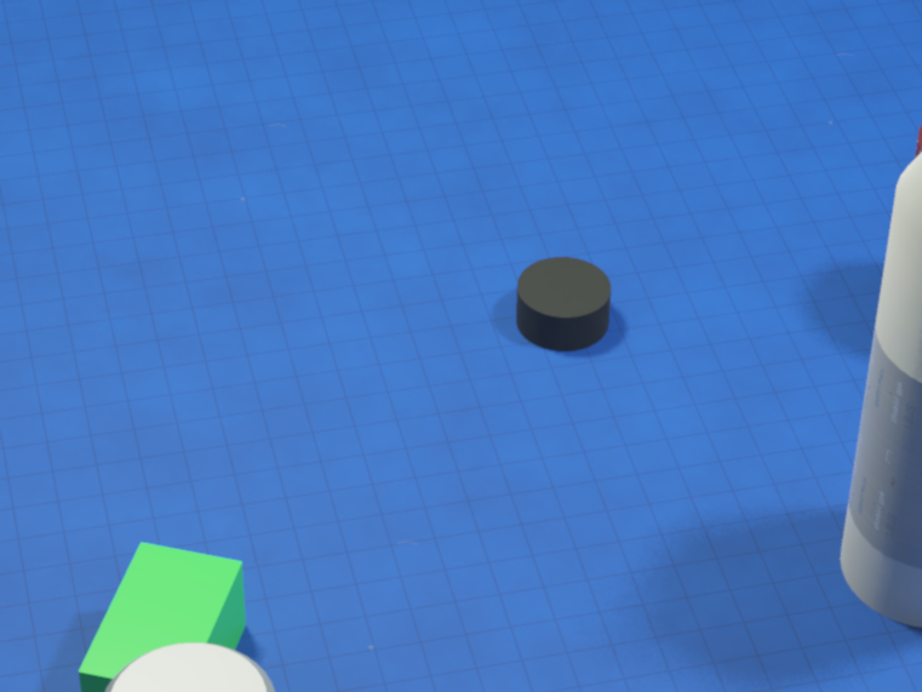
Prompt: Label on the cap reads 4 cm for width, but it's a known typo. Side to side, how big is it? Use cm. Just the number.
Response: 5

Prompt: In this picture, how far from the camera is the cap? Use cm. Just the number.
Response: 148

